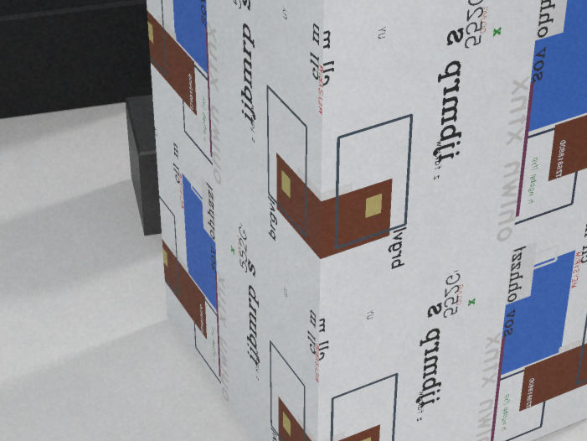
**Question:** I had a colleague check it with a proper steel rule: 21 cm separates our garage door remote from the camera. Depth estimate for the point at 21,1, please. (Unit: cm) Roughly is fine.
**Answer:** 41 cm.

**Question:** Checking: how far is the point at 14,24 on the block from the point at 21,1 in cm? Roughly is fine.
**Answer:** Approximately 1 cm.

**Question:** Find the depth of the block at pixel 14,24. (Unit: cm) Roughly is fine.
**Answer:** Roughly 40 cm.

